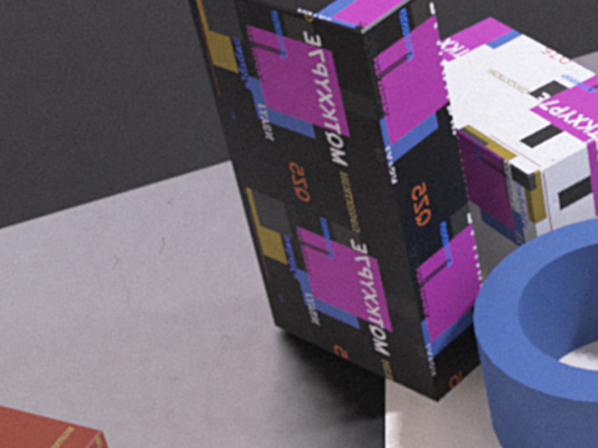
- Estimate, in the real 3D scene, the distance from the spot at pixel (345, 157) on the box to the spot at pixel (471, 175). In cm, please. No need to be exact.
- 9 centimetres
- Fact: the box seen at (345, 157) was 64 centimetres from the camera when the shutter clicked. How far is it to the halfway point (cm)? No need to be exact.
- 32 centimetres
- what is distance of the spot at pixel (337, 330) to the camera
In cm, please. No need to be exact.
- 71 centimetres
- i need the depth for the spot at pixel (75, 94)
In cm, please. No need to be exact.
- 260 centimetres
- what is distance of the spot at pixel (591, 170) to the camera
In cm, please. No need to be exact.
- 69 centimetres
